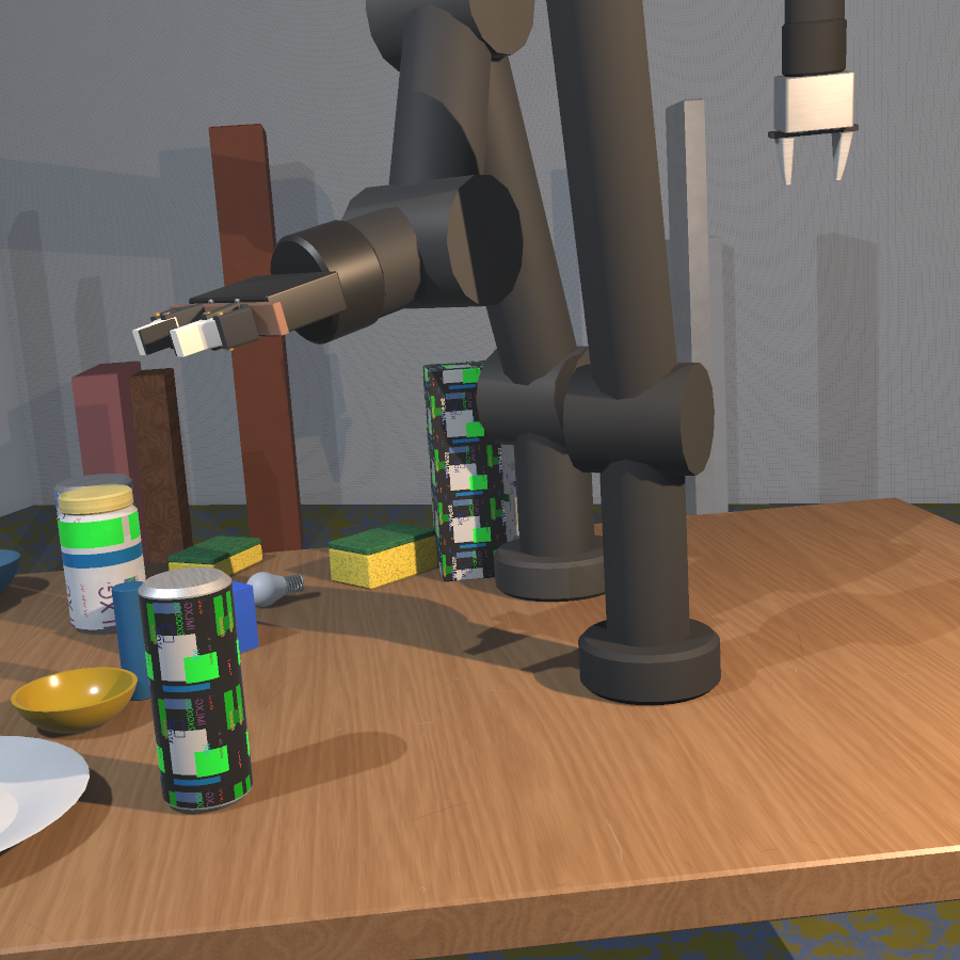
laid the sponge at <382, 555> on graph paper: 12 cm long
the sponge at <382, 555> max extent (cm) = 12
